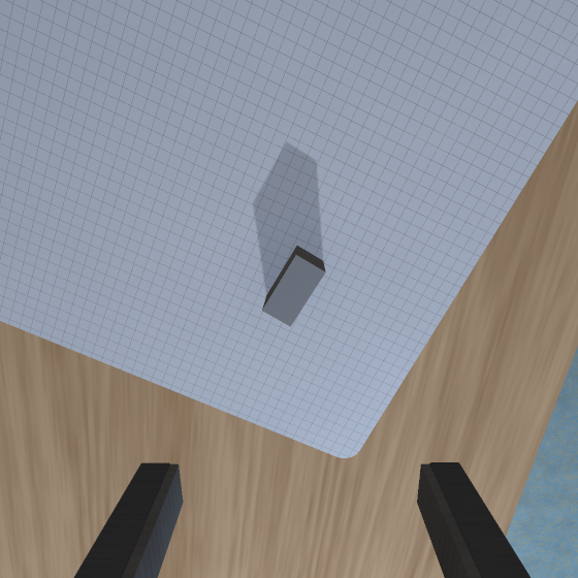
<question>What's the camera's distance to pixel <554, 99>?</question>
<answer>About 232 millimetres.</answer>
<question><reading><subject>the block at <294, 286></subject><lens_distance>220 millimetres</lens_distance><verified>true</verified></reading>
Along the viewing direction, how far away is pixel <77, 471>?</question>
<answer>The depth is 303 millimetres.</answer>
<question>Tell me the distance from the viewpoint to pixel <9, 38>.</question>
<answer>213 millimetres from the camera.</answer>
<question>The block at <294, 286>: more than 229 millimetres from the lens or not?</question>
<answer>No</answer>
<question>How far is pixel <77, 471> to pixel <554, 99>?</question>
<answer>I get 409 millimetres.</answer>
